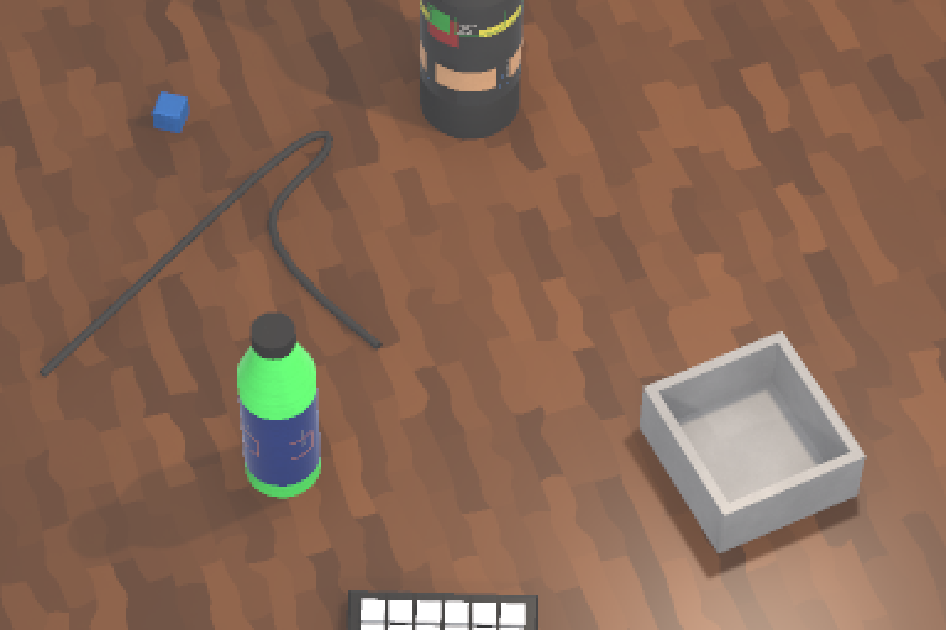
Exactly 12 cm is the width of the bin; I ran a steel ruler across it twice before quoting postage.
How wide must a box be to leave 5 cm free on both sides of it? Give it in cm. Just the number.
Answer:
22
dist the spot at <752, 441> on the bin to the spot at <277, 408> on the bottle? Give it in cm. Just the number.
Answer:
35
